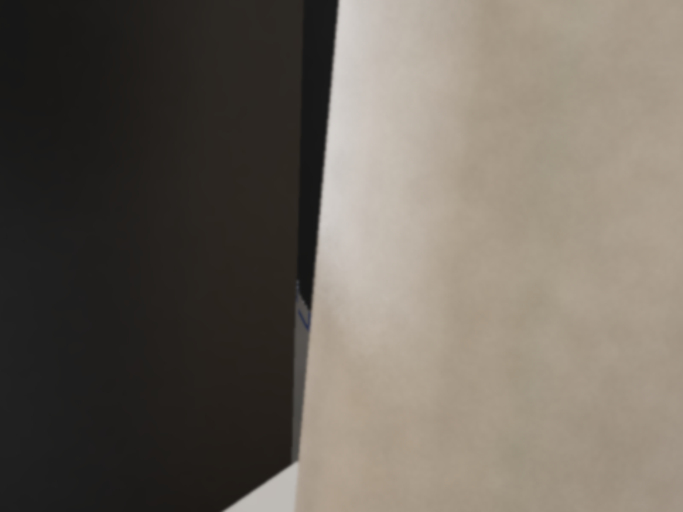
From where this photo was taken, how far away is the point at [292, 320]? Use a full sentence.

Along the camera's viewing axis, the point at [292, 320] is 75.2 cm out.

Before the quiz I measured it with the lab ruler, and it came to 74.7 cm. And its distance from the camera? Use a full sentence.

The point at [292, 320] is at a depth of 74.7 cm.

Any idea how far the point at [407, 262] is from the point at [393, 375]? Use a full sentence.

Taking depth into account, the point at [407, 262] and the point at [393, 375] are 1.9 cm apart.

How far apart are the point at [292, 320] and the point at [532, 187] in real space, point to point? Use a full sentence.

The straight-line distance between the point at [292, 320] and the point at [532, 187] is 37.7 cm.

